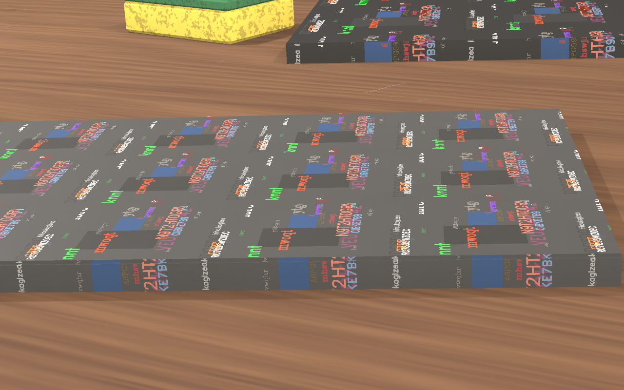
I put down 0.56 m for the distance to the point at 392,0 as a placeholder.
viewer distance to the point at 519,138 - 0.45 m
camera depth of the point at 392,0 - 0.75 m
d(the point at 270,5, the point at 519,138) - 0.3 m
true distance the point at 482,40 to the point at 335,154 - 0.21 m
